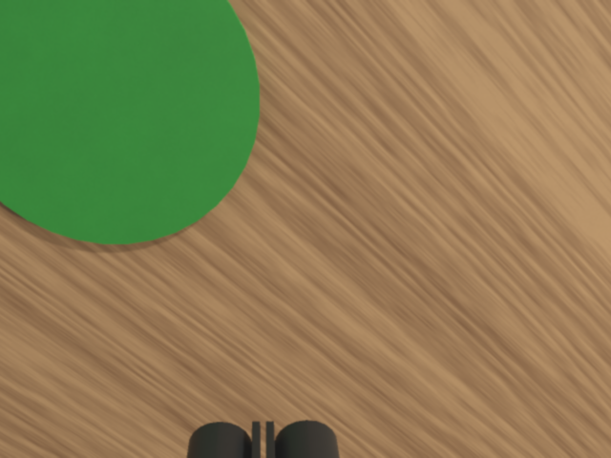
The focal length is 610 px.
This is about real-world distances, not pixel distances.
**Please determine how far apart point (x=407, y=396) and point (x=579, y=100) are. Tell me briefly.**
Straight line: 0.118 metres.

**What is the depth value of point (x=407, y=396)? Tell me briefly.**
0.228 metres or so.

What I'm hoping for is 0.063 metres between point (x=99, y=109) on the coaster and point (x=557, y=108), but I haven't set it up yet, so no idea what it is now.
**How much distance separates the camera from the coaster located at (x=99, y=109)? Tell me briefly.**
Maybe 0.174 metres.

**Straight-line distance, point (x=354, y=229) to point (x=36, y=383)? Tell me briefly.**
Close to 0.126 metres.

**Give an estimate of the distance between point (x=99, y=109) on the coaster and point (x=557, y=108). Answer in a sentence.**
That's roughly 0.135 metres.

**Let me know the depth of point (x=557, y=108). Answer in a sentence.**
I'd say 0.186 metres.

